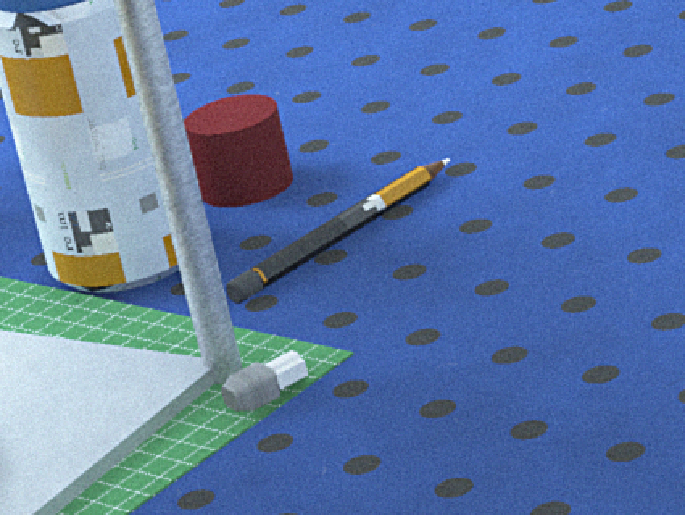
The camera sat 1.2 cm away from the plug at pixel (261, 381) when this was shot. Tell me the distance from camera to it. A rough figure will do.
That 1.2 cm doesn't fit this picture. I'd estimate 1.2 m.
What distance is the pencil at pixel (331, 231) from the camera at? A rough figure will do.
The camera is 1.4 m from the pencil at pixel (331, 231).
